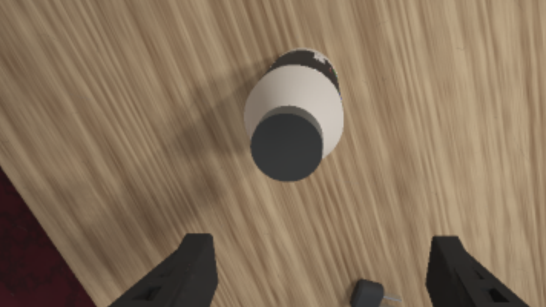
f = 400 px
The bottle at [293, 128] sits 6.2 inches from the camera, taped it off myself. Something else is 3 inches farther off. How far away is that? 9.2 inches
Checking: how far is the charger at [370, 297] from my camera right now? 12.7 inches
